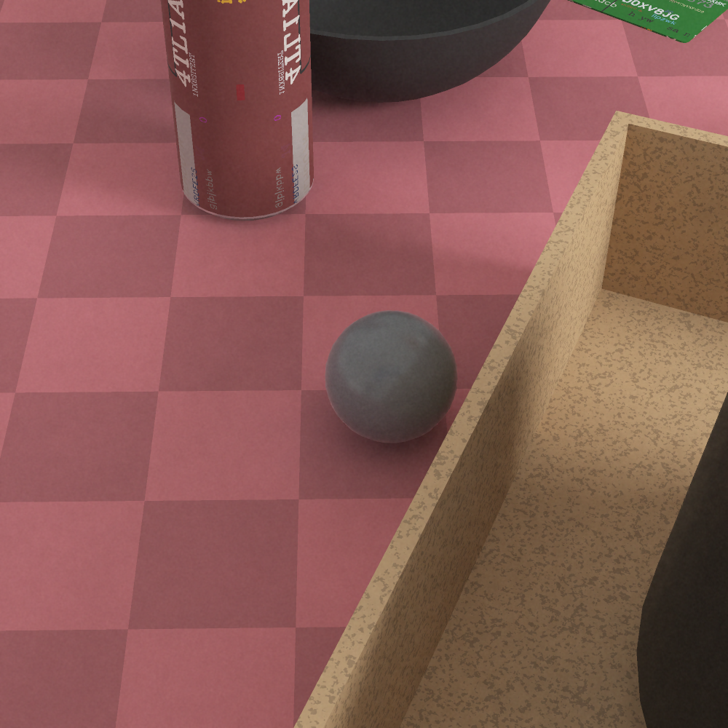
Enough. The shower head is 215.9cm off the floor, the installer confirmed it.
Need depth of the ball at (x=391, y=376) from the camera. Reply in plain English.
The camera is separated from the ball at (x=391, y=376) by 42.6cm.
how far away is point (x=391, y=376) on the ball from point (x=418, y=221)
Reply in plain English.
The distance from point (x=391, y=376) on the ball to point (x=418, y=221) is 12.9cm.
